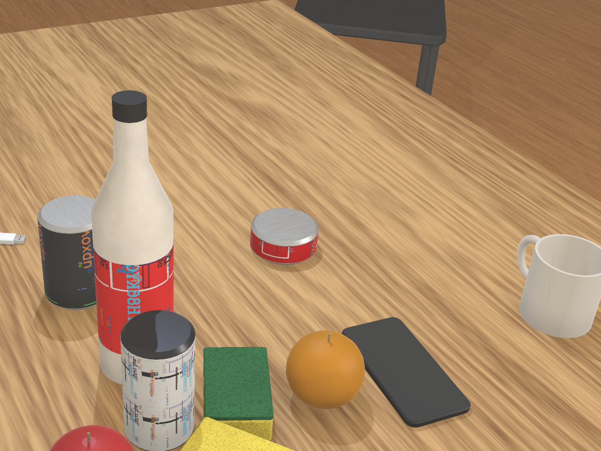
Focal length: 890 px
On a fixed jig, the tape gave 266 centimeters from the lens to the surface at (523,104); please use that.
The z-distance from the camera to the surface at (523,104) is 266 centimeters.
